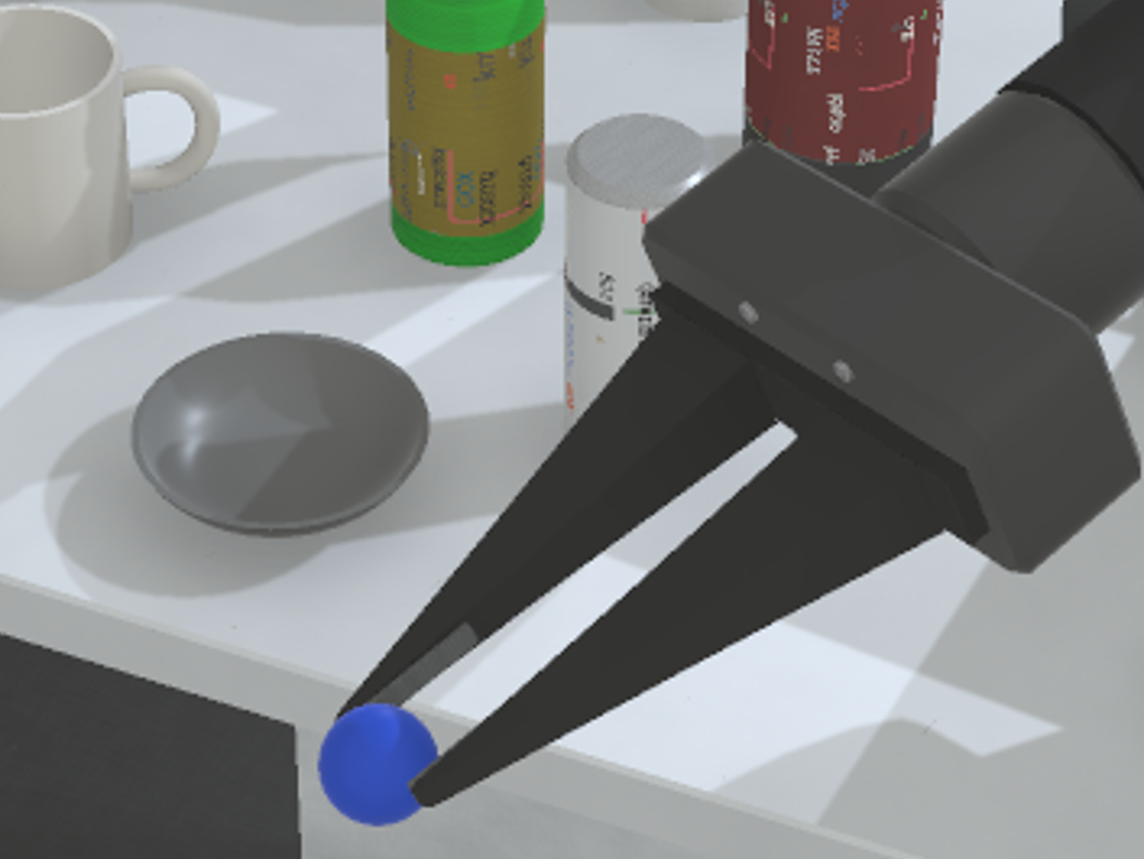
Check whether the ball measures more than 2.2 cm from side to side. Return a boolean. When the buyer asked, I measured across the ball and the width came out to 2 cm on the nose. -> False
